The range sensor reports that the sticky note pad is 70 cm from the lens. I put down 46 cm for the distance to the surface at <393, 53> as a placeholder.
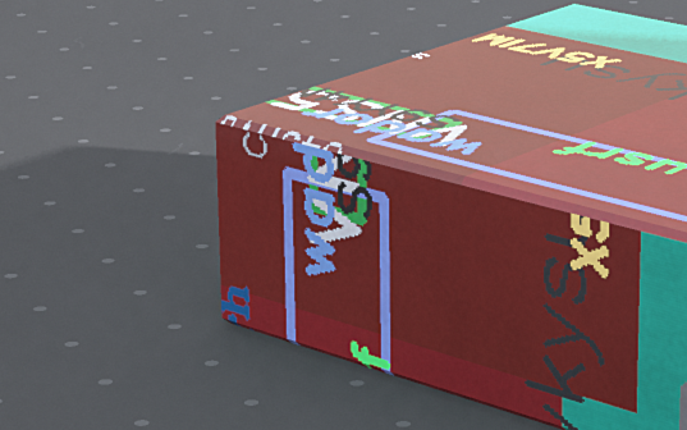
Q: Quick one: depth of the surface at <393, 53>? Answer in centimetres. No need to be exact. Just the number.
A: 42
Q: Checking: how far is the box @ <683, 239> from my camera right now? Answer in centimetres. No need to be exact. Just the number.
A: 25
